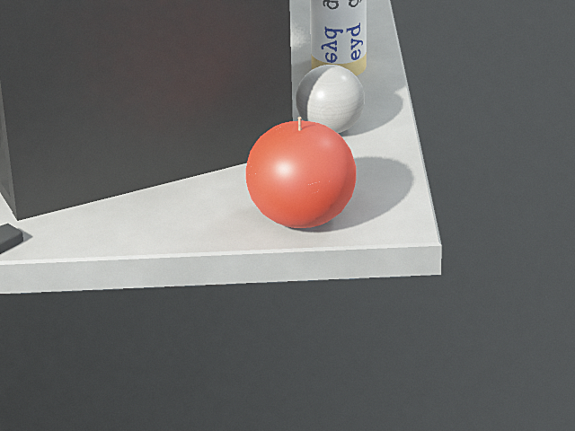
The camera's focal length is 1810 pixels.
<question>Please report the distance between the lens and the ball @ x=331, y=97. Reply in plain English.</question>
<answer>Depth: 1.46m.</answer>
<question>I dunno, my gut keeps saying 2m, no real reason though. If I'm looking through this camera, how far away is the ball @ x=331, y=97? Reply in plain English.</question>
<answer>1.46m from the camera.</answer>
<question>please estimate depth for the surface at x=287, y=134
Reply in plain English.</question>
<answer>Approximately 1.34m.</answer>
